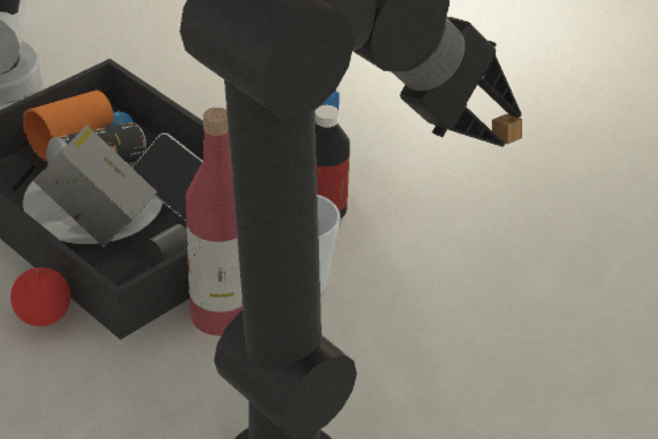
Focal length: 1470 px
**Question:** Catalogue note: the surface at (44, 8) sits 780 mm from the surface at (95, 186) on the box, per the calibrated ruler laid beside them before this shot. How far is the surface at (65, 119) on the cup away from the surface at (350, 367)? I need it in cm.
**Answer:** Straight line: 83.4 cm.

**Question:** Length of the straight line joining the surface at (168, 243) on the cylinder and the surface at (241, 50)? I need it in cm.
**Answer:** I get 88.3 cm.

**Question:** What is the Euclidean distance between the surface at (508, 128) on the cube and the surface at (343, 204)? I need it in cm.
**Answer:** I get 55.3 cm.

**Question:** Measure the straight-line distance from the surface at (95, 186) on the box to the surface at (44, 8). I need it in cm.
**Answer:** Using the given value, 78 cm.

